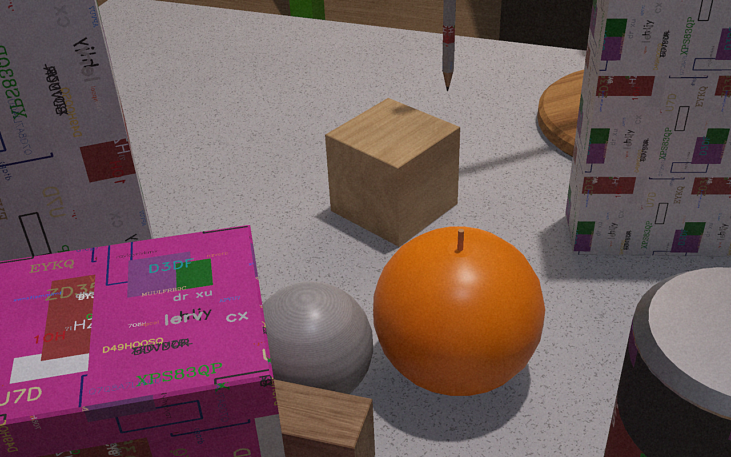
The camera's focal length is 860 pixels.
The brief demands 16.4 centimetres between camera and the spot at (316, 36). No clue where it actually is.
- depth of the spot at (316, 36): 71.2 centimetres
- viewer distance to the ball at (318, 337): 36.3 centimetres
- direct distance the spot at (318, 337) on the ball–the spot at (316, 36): 40.6 centimetres
